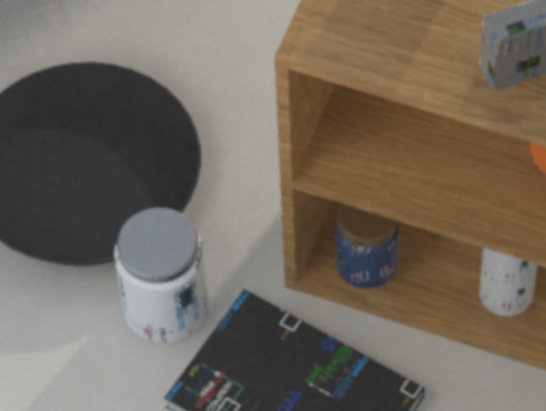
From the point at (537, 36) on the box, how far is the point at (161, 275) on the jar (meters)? 0.5
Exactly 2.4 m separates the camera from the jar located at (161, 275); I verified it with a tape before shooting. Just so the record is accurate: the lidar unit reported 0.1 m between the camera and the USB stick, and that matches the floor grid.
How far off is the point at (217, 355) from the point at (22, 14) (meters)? 0.5
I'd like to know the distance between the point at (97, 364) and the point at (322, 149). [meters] 0.3
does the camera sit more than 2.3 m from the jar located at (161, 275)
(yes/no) Yes
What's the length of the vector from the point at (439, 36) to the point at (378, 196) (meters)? 0.2
